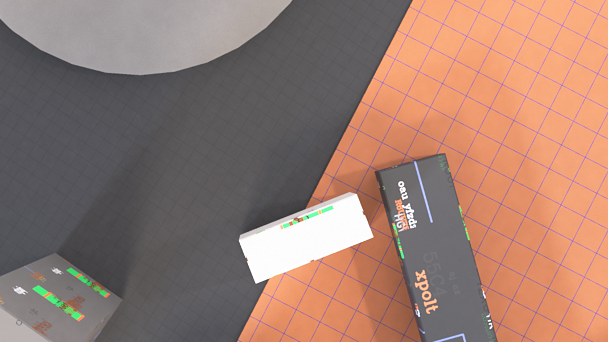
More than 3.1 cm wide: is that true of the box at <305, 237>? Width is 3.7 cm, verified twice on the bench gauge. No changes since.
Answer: Yep.
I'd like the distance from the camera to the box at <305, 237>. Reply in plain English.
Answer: Along the camera's viewing axis, the box at <305, 237> is 119.8 cm out.
